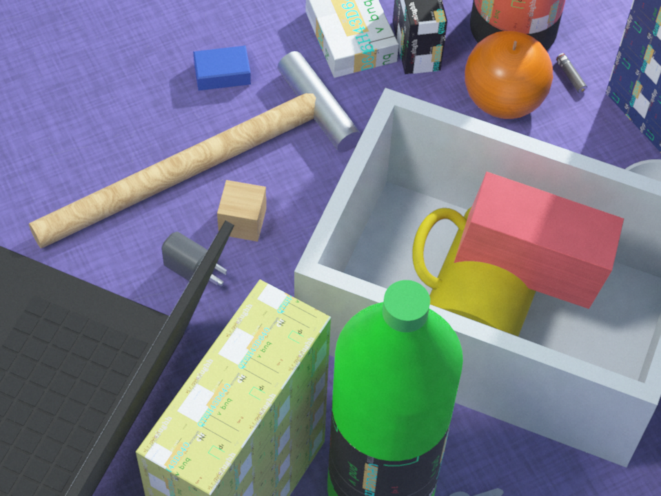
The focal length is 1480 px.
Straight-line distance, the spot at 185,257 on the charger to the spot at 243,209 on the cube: 7 centimeters.
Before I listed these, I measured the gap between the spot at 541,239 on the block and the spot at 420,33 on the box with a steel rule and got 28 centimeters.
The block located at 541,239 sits 115 centimeters from the camera.
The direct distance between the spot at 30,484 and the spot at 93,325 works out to 15 centimeters.
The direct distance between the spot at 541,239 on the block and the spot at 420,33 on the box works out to 28 centimeters.
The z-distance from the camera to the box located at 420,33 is 134 centimeters.
